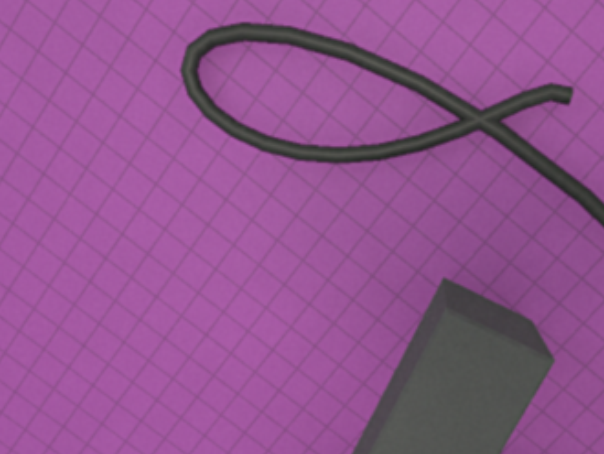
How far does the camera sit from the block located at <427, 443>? Approximately 188 millimetres
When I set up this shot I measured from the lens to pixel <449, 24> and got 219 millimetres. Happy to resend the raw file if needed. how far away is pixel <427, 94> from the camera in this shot Approximately 218 millimetres
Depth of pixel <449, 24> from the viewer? 219 millimetres
